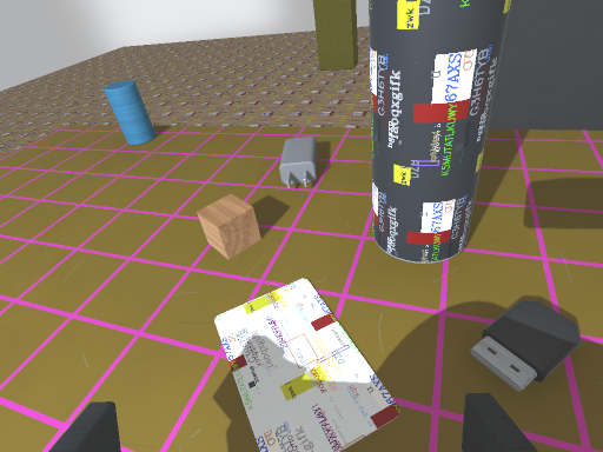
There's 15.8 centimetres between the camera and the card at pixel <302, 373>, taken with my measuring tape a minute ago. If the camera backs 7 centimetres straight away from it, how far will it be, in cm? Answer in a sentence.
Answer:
Going by the figure you gave, it's 22.8 centimetres.
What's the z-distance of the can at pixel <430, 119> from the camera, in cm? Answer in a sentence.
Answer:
That's 14.8 centimetres.
